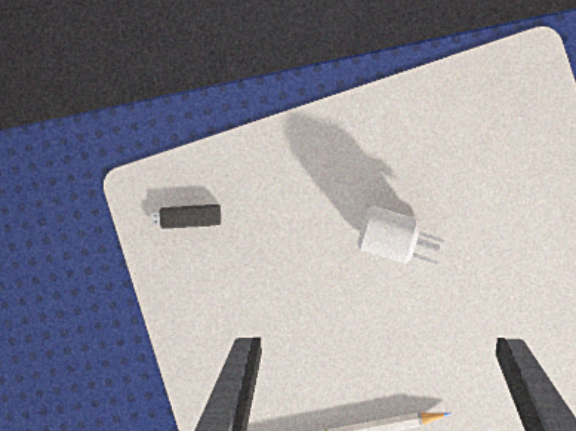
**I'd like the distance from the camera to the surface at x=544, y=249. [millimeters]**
336

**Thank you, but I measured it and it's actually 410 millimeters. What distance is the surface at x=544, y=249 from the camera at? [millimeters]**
410

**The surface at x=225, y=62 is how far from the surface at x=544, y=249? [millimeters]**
1188

